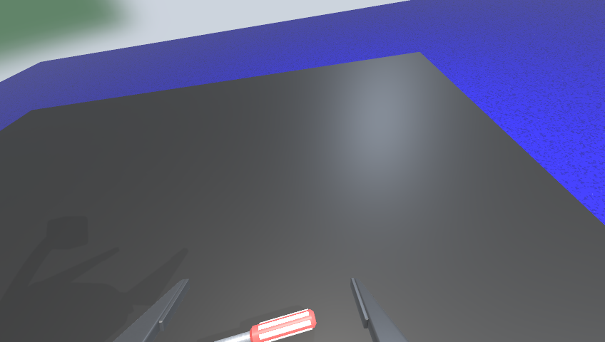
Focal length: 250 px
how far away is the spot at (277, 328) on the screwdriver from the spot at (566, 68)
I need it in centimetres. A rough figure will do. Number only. 261
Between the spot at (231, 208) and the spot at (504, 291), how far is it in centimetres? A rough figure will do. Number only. 35
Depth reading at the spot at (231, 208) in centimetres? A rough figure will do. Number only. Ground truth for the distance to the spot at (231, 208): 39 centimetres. 39
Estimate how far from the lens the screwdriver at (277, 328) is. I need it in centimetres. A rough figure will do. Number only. 25
